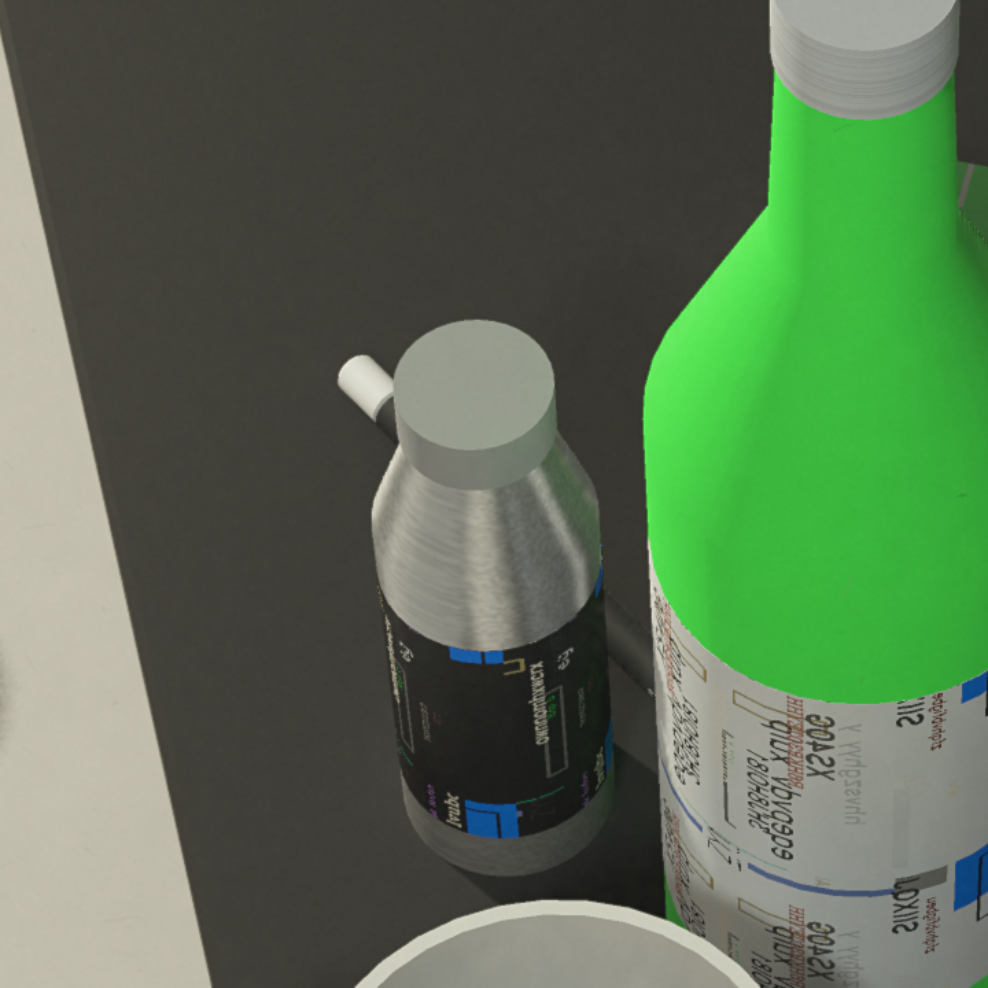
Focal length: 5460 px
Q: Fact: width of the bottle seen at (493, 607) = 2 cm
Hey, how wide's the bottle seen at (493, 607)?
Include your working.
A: Real span ≈ 2.0 cm (your figure)
Answer: 2.0 cm
